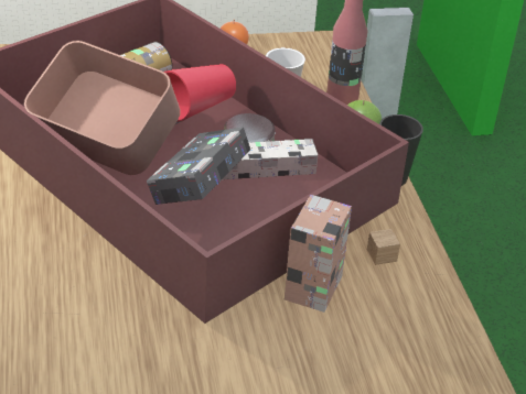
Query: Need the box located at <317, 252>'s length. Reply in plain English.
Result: Along its longest axis, the box located at <317, 252> measures 0.5 feet.
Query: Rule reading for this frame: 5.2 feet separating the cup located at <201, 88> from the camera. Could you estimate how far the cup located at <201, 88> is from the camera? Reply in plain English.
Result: Seen from the camera, the cup located at <201, 88> lies at a depth of 5.2 feet.
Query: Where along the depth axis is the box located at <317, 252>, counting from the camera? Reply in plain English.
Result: Measured from the camera, the box located at <317, 252> is 4.3 feet away.
